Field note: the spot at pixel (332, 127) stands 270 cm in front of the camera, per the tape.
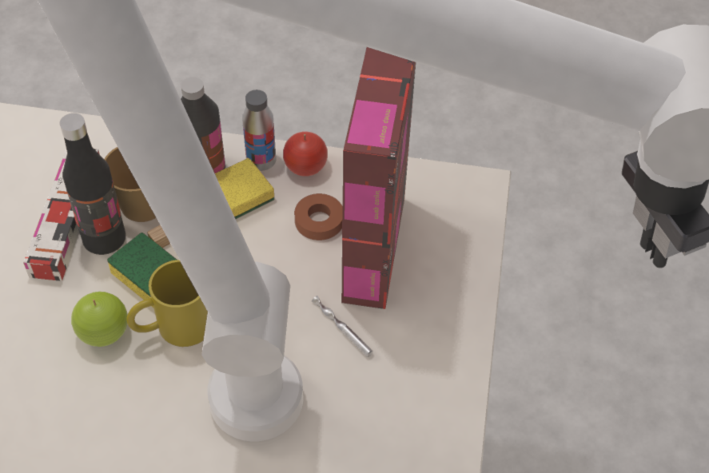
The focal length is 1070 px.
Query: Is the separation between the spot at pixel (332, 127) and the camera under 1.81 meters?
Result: Nope.
